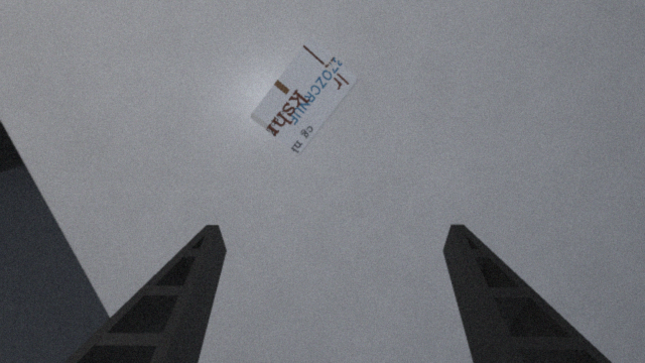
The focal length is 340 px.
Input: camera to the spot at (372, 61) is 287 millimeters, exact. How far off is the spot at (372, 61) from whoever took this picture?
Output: 287 millimeters.
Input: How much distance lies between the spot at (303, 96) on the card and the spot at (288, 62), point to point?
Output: 29 millimeters.
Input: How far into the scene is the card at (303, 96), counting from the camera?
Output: 282 millimeters.
